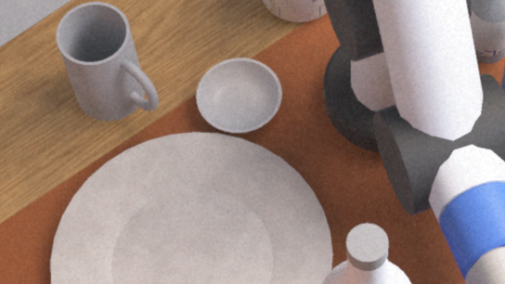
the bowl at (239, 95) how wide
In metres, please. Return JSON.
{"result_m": 0.08}
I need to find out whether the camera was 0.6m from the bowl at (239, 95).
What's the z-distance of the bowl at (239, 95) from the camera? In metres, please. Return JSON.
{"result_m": 1.43}
